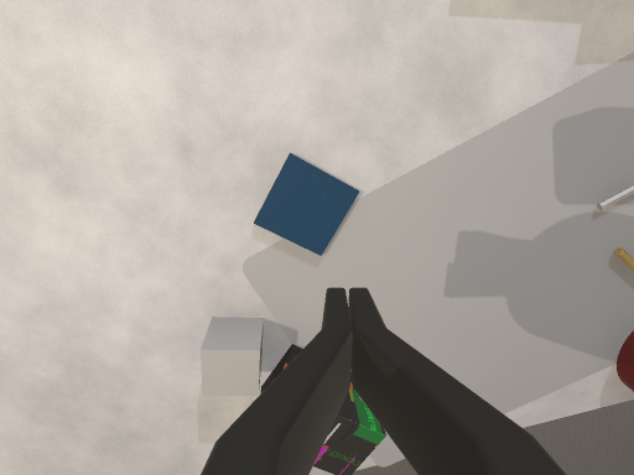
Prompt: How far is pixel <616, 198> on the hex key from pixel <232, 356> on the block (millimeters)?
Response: 276 millimetres.

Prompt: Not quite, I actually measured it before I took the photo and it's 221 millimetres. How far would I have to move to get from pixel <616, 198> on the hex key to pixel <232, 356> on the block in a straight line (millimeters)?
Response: 221 millimetres.

